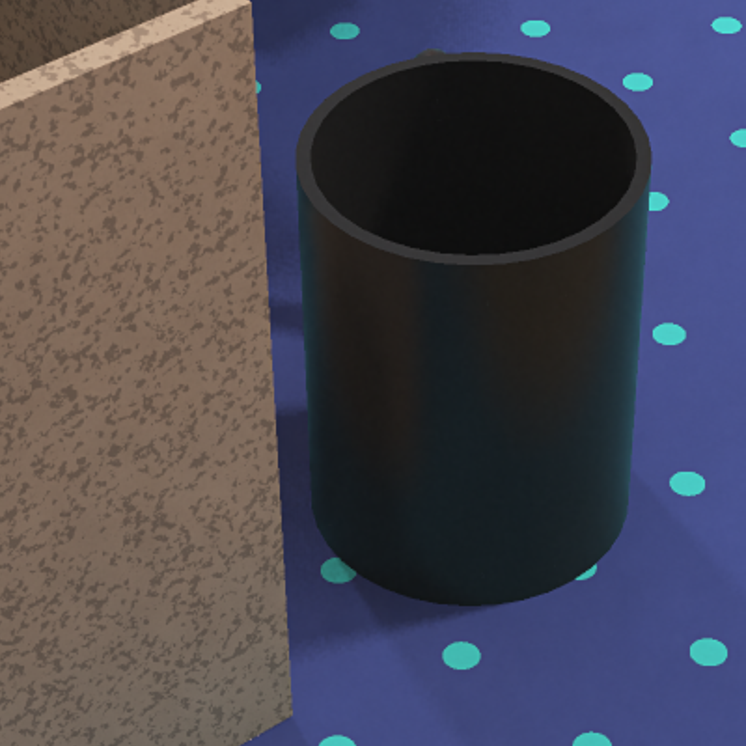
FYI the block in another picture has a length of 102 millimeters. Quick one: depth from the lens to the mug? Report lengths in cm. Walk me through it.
Actual size ~ 11.5 cm
Edge pixels: (443, 602), (480, 53)
Apparent size = sqrt((480 - 443)**2 + (602 - 53)**2) = 550 px
Focal length ~ 2680 px
Distance = focal length * actual size / apparent size = 2680 * 11.5 / 550 = 56.0 cm
